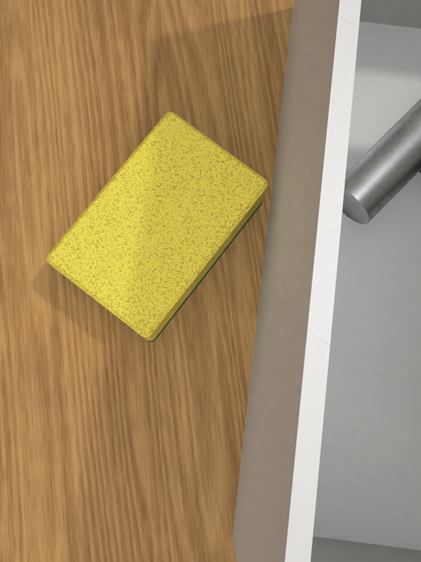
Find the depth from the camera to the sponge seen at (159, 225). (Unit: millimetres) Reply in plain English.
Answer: About 290 millimeters.
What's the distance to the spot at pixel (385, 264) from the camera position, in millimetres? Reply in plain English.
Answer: About 317 millimeters from the camera.
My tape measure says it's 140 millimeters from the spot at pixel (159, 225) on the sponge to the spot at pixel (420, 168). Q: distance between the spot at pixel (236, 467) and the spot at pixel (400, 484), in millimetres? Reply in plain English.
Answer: It comes to 82 millimeters.
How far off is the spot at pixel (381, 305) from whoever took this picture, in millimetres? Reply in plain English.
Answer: 305 millimeters from the camera.
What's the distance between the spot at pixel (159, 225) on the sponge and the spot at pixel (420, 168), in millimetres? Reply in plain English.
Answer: The stated value is 140 millimeters.
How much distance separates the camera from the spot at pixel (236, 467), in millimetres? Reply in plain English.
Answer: That's 293 millimeters.
